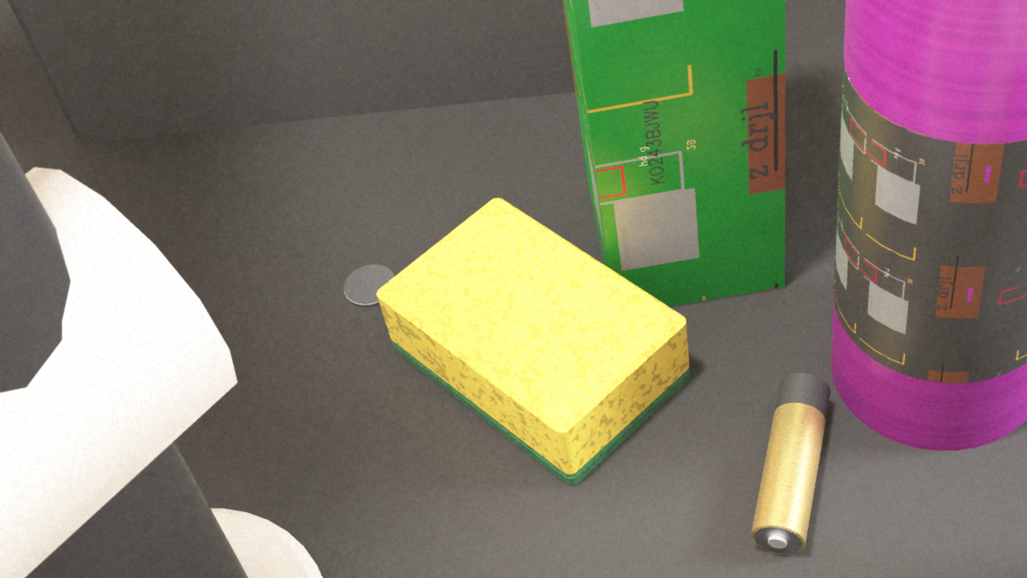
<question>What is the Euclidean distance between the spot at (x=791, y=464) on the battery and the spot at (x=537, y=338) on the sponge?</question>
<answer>roughly 10.1 centimetres</answer>
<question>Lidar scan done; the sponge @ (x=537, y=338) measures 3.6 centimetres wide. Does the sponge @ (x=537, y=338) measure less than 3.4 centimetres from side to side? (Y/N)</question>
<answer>N</answer>
